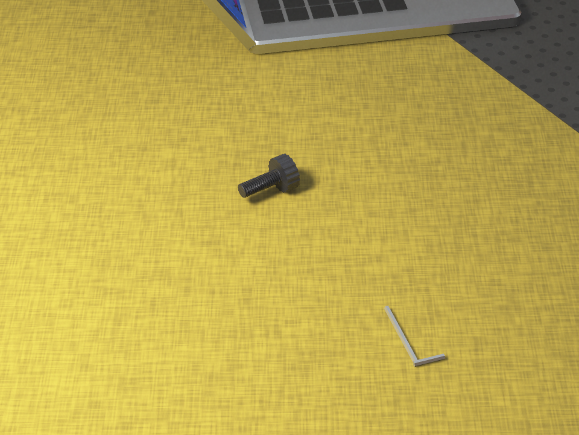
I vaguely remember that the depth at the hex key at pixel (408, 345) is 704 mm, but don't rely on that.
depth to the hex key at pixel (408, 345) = 806 mm
